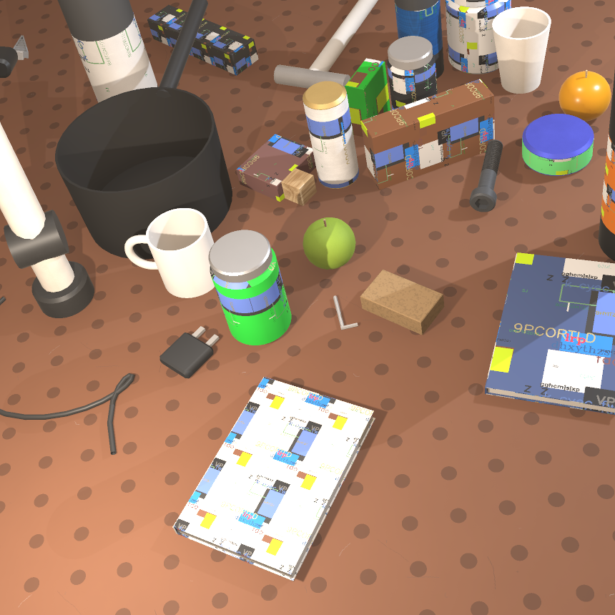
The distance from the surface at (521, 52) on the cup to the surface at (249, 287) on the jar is 51.1 cm.
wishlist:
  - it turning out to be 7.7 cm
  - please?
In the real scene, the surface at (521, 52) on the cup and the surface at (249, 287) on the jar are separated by 51.1 cm, point to point.
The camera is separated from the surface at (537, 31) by 124.2 cm.
